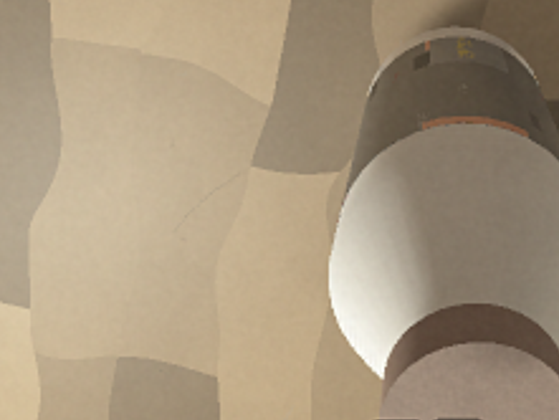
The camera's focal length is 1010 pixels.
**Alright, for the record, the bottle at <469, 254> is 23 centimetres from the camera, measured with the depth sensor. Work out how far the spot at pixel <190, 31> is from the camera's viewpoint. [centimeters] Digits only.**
43

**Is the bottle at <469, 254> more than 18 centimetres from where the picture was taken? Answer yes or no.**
yes

